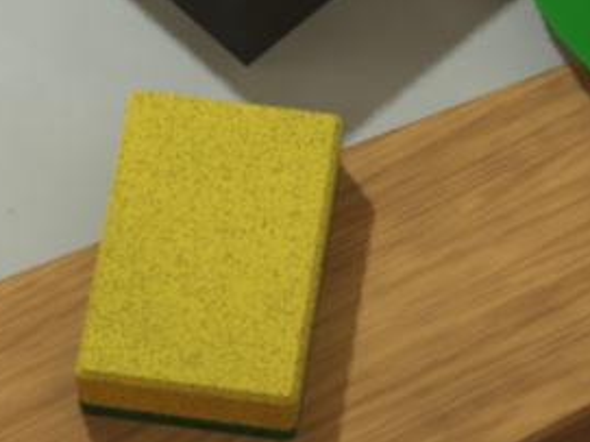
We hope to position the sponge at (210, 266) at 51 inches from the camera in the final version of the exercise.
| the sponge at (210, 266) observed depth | 42.9 inches. |
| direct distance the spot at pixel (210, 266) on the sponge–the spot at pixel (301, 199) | 1.4 inches. |
